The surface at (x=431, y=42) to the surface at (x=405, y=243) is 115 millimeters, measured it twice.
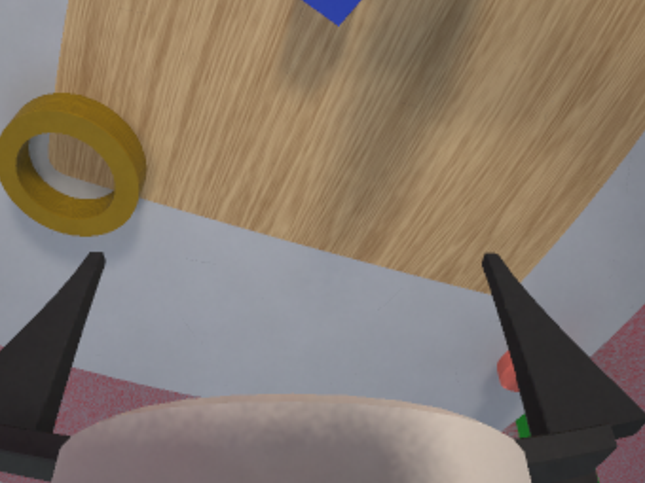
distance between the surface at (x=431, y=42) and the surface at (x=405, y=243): 115 millimeters
